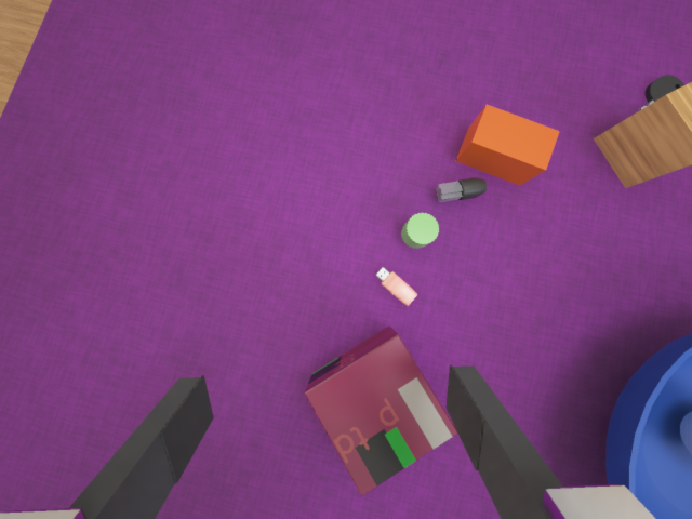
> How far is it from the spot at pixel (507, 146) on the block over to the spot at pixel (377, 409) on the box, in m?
0.185
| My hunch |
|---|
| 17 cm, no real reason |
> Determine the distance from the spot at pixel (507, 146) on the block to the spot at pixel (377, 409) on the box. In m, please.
0.185
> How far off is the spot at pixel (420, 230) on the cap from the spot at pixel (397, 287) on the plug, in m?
0.042
